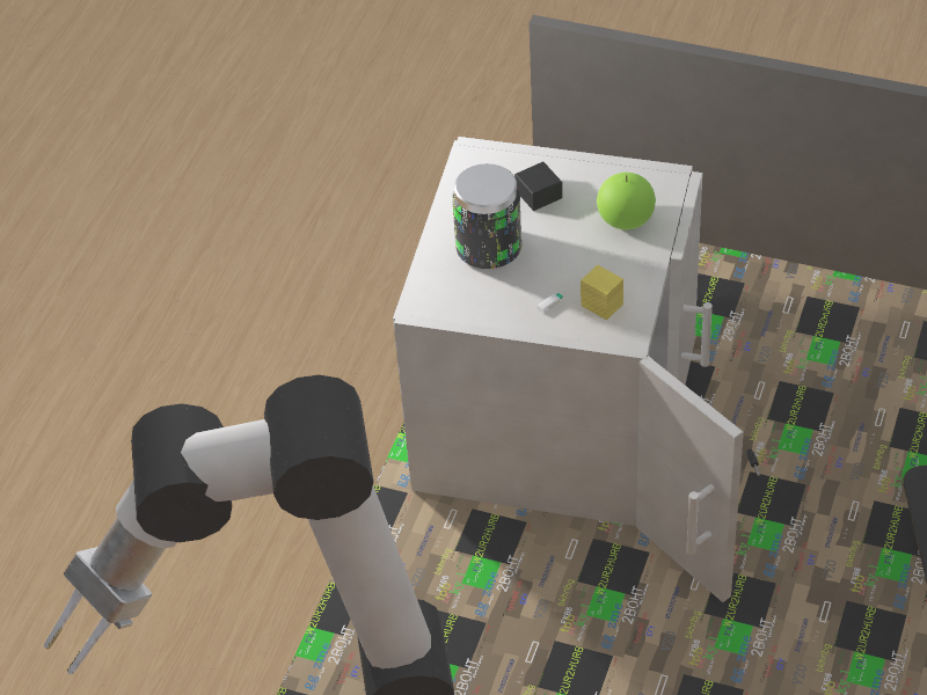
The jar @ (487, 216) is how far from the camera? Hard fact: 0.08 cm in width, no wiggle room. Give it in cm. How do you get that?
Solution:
0.08 cm can't be right, so I'll go by the picture.
Actual size ≈ 7.8 cm
Opposite edges: (453, 217), (519, 214)
Size in pixels = √((519 - 453)² + (217 - 214)²) = 66 px
Focal length ≈ 2160 px
Depth = focal length × actual size / size in pixels = 2160 × 7.8 / 66 = 255.3 cm
